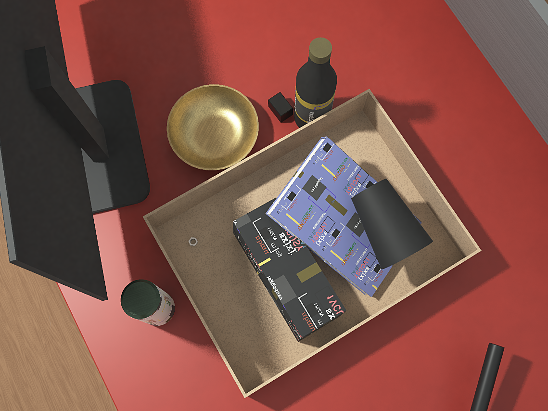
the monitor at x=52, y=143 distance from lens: 81.7 cm
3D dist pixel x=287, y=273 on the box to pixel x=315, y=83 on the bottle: 27.3 cm
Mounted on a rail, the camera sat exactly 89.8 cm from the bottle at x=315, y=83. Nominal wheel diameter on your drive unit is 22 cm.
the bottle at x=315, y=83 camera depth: 89.8 cm
